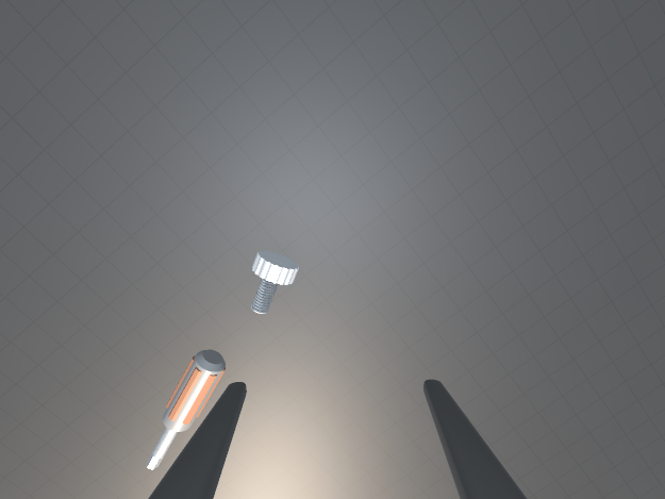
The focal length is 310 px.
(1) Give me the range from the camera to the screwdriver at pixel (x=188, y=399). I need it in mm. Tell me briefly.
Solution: Maybe 182 millimetres.
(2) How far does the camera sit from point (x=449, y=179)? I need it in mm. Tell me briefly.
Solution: Maybe 179 millimetres.
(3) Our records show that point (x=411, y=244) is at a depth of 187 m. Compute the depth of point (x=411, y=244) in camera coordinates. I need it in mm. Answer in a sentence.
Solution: I think there's been a mix-up: it looks like 187 millimetres, not 187 m.
